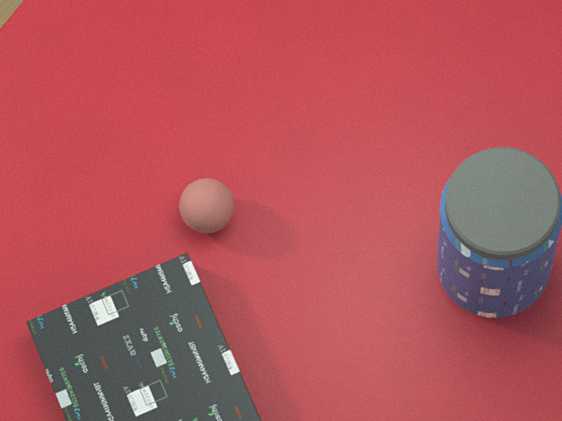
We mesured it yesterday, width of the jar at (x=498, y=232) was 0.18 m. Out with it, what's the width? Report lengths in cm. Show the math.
True span = 18.0 cm (given)
No estimate is needed, so the answer is 18.0 cm.
